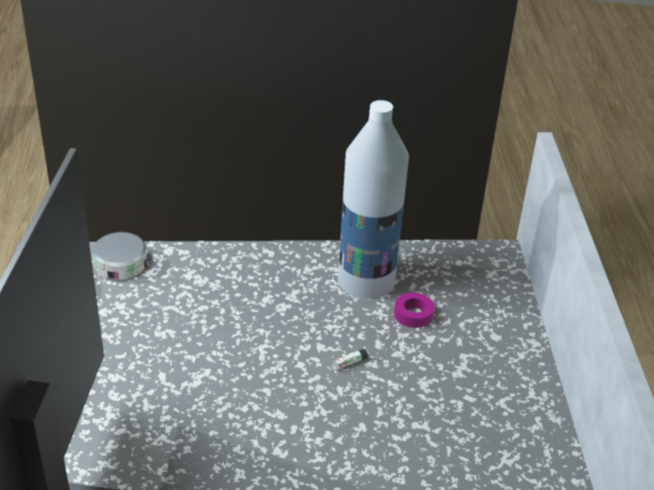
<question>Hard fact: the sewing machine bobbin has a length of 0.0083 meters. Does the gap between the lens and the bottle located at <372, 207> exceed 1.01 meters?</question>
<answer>Yes.</answer>
